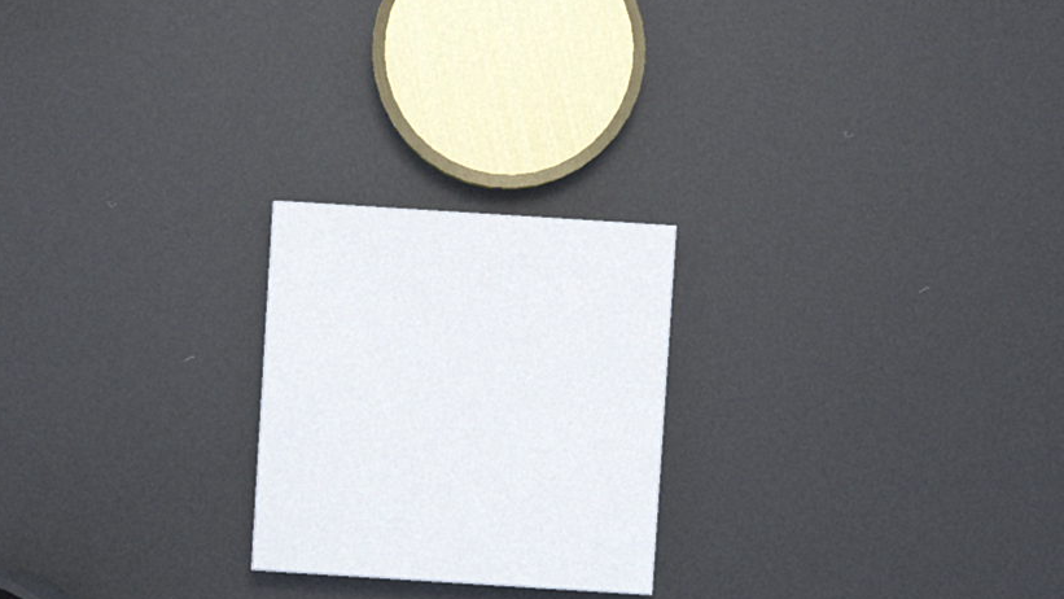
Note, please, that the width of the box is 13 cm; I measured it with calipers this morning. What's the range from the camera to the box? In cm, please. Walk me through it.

Physical size = 13.0 cm (given)
Edges: (261, 385), (664, 410)
Size in pixels = √((664 - 261)² + (410 - 385)²) = 404 px
Focal length ≈ 3280 px
Depth = focal length × physical size / size in pixels = 3280 × 13.0 / 404 = 105.5 cm
